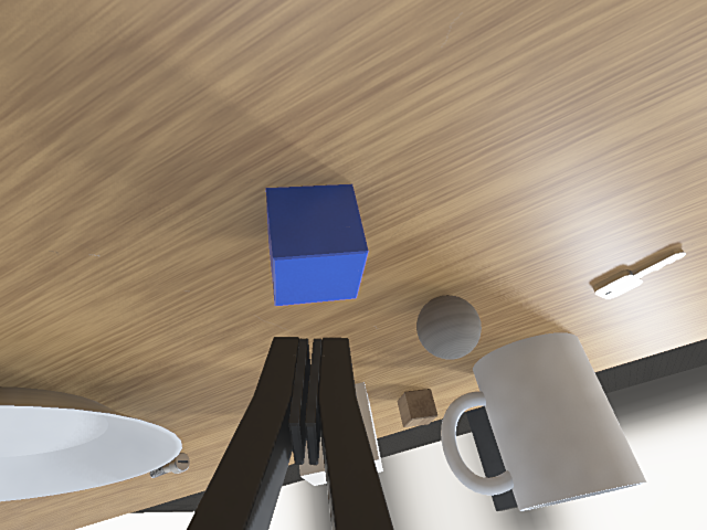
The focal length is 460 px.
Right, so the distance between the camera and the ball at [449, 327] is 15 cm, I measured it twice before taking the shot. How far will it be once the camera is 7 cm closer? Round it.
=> 8 cm.
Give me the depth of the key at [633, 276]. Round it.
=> 17 cm.
